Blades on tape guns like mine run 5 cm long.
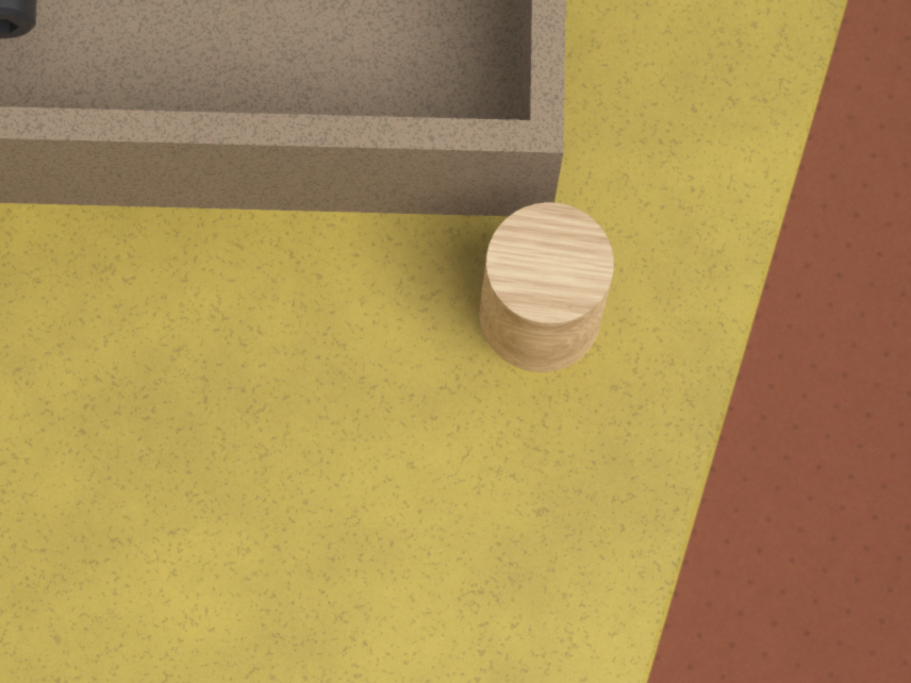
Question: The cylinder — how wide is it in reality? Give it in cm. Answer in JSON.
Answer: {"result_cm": 5}

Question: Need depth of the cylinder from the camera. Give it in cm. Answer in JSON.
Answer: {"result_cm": 141}

